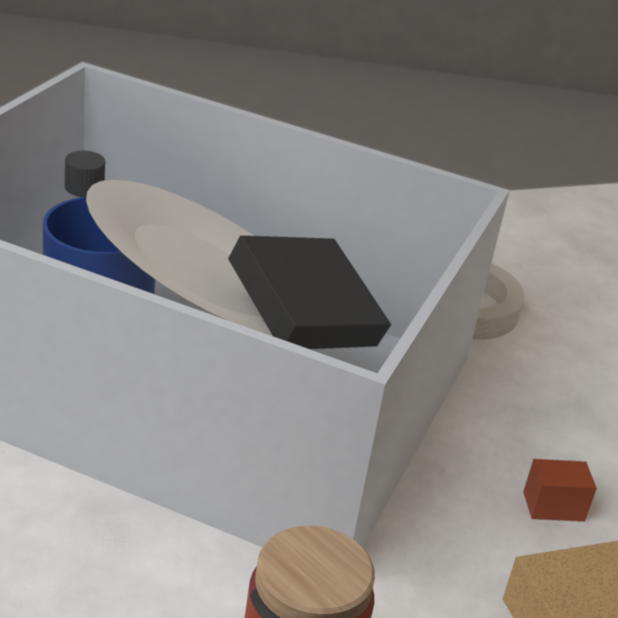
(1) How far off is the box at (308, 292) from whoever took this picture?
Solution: The depth is 33 inches.
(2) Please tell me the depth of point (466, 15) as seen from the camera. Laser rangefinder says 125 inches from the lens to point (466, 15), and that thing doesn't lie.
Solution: You said it's 125 inches.
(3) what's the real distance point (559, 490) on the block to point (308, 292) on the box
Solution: Straight line: 9 inches.
